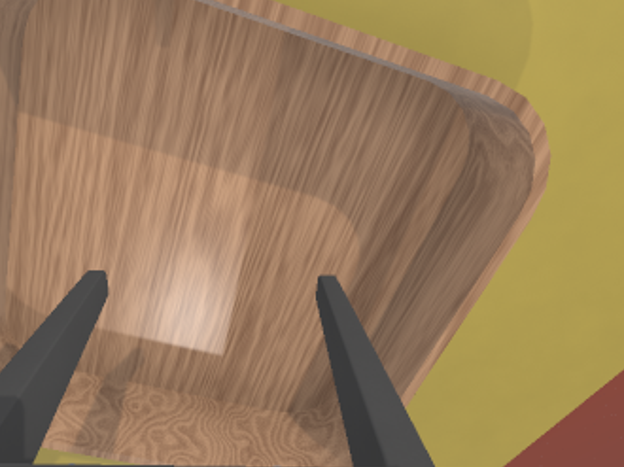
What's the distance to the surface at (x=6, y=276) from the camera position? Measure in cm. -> It's 22.6 cm away.
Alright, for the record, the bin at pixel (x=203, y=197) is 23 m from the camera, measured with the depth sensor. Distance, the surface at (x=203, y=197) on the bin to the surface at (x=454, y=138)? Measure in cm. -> Roughly 14.5 cm in a straight line.
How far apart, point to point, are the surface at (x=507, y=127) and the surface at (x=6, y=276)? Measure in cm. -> It's about 29 cm.
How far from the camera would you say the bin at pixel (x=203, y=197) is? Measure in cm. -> That 23 m doesn't fit this picture. I'd estimate 22.6 cm.
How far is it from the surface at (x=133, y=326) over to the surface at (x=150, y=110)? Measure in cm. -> Straight line: 14.6 cm.
